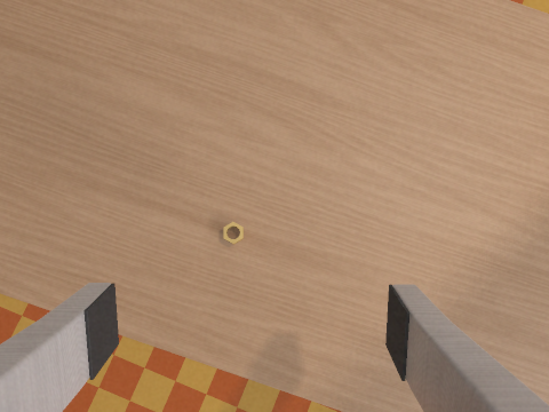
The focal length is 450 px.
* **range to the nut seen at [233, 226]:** 22.7 cm.
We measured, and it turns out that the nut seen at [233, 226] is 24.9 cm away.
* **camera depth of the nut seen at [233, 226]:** 24.9 cm.
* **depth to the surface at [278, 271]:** 25.1 cm.
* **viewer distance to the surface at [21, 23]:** 27 cm.
